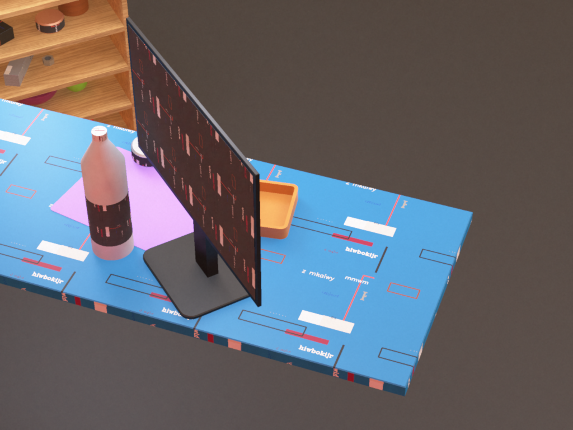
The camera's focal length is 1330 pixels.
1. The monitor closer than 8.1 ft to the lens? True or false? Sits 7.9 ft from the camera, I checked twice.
true
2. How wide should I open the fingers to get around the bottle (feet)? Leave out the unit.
0.3
